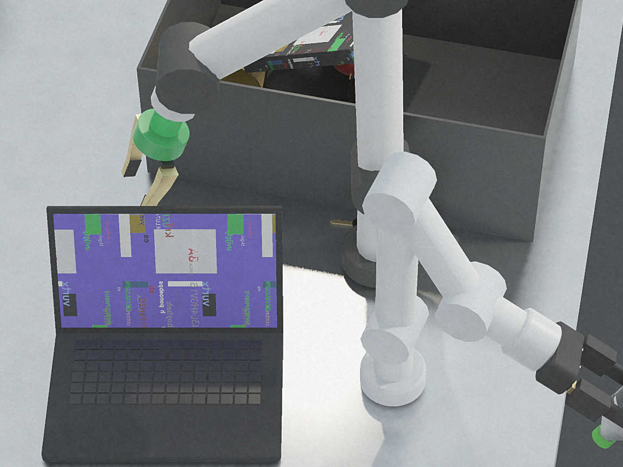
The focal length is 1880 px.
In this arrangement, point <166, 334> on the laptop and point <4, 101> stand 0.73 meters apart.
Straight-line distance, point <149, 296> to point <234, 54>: 0.53 meters.
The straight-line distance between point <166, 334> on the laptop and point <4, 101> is 0.73 meters.
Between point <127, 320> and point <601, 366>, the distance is 0.88 meters.
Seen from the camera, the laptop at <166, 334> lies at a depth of 3.48 meters.
